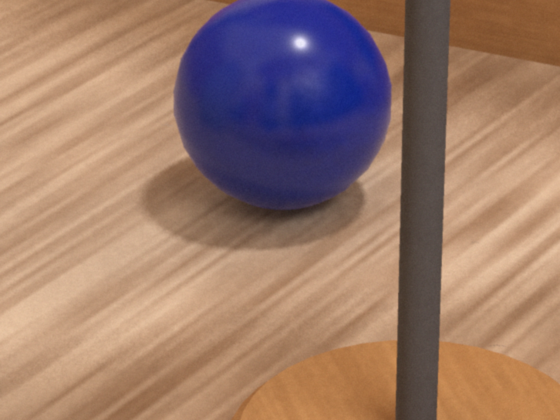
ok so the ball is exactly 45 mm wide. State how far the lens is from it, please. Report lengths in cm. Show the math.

Physical span = 4.5 cm, as given
Edge pixels: (205, 23), (359, 176)
Span in the image = √((359 - 205)² + (176 - 23)²) = 217 px
Focal length ≈ 2560 px
Depth = focal length · physical span / span in the image = 2560 · 4.5 / 217 = 53.1 cm
